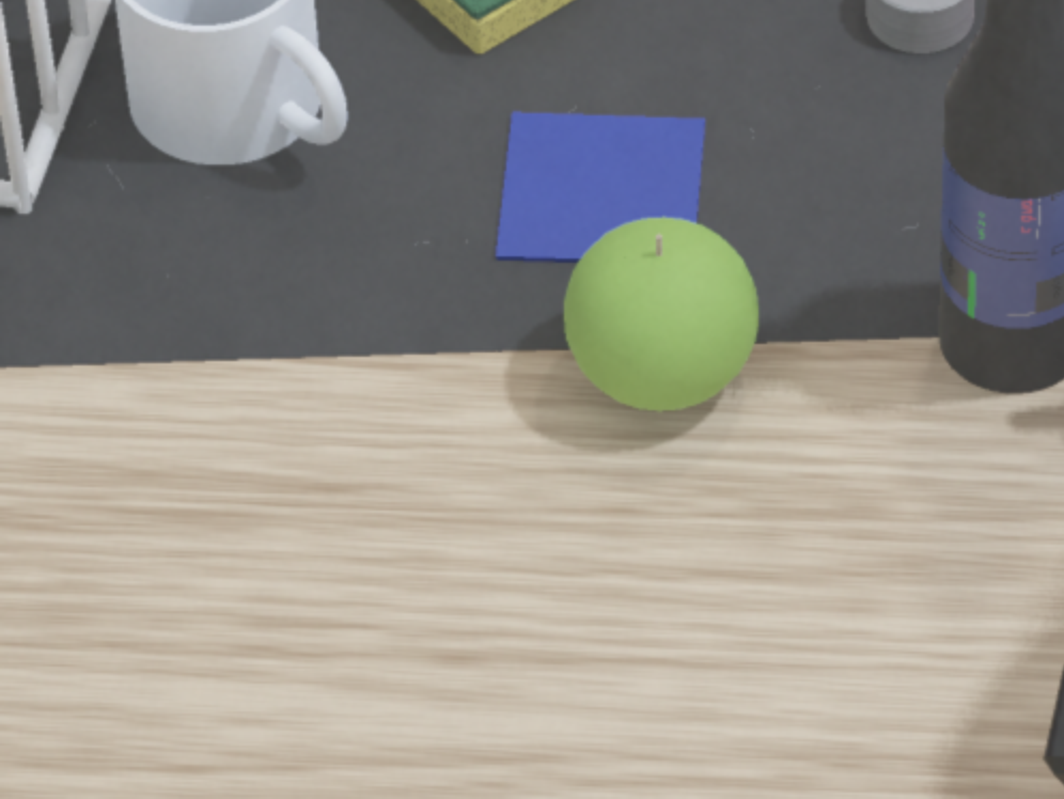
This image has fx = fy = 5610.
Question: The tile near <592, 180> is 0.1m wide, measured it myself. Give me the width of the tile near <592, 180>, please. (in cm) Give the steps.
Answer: Actual size: about 10.0 cm (your figure)
No estimate is needed, so the answer is 10.0 cm.
